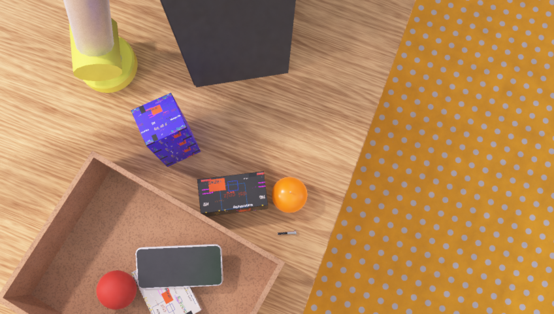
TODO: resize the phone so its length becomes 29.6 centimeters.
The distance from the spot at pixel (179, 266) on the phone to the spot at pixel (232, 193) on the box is 16.8 centimeters.
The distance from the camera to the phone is 104.5 centimeters.
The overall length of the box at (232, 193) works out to 12.6 centimeters.
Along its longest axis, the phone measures 16 centimeters.
